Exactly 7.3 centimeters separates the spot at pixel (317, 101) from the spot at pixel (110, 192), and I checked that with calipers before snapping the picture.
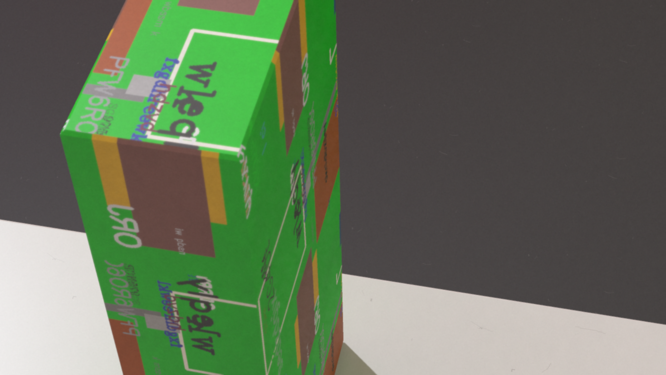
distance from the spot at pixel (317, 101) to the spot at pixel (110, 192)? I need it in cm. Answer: 7.3 centimeters
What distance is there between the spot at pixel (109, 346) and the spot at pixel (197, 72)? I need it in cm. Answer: around 19.7 centimeters
